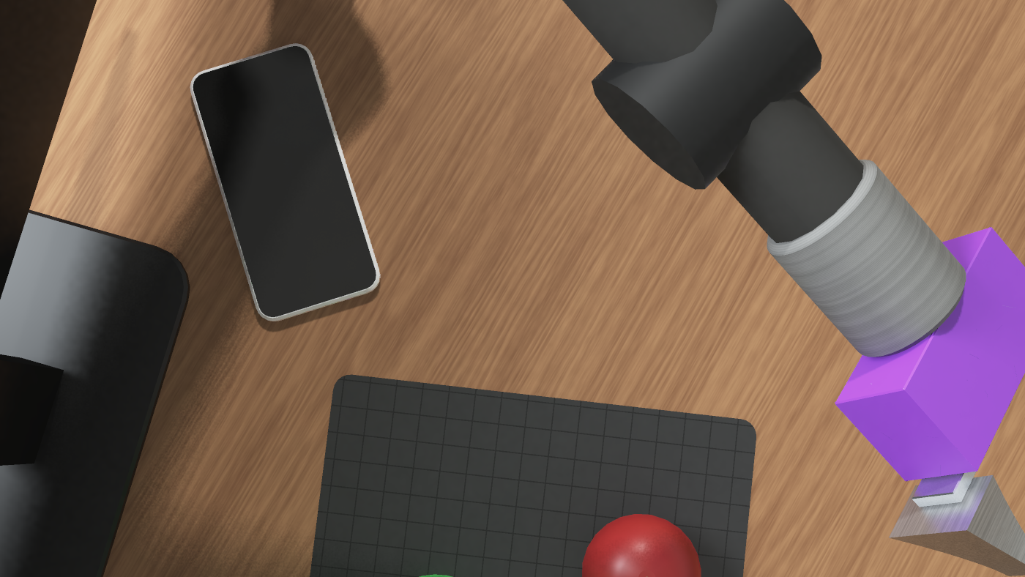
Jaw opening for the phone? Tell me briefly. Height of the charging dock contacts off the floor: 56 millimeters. About 74 millimeters.
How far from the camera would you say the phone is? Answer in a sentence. The phone sits about 871 millimeters away.
